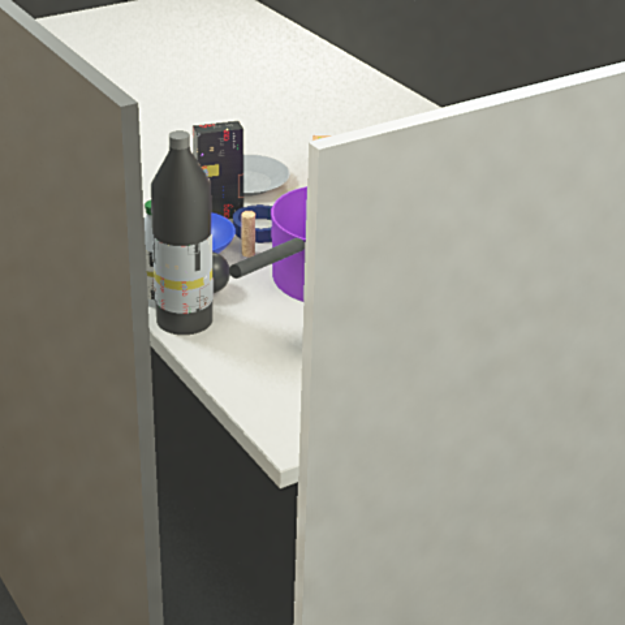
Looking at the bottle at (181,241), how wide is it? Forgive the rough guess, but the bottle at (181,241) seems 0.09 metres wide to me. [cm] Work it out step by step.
Distance ≈ 185.5 cm
Opposite edges: (153, 234), (211, 231)
Apparent size = sqrt((211 - 153)^2 + (234 - 231)^2) = 58 px
Focal length ≈ 1280 px
Actual size = distance * apparent size / focal length = 185.5 * 58 / 1280 = 8.4 cm
